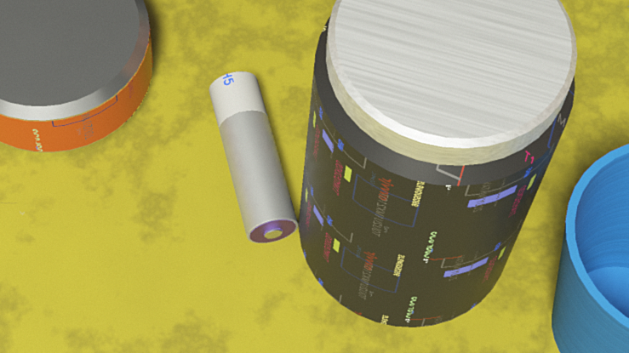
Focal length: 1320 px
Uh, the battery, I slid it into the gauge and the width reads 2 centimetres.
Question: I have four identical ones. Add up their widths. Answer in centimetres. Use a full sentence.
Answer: It works out to 8 centimetres.

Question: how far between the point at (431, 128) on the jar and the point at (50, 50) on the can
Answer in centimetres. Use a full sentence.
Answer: Taking depth into account, the point at (431, 128) on the jar and the point at (50, 50) on the can are 19.6 centimetres apart.

